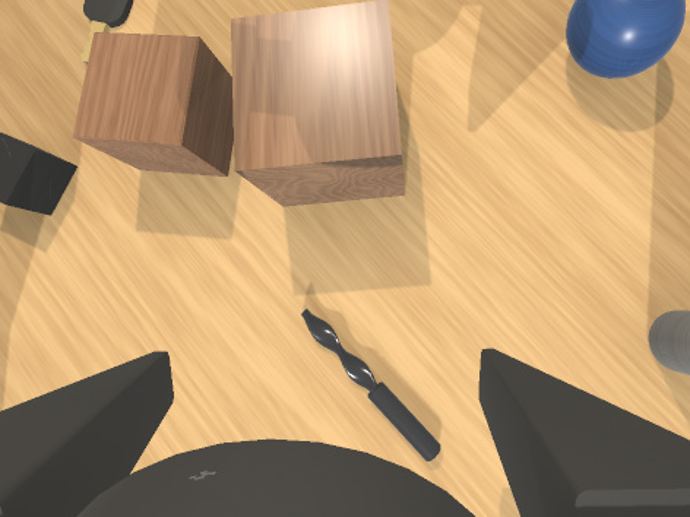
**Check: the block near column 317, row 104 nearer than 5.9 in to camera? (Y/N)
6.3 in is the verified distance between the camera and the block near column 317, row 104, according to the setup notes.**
N

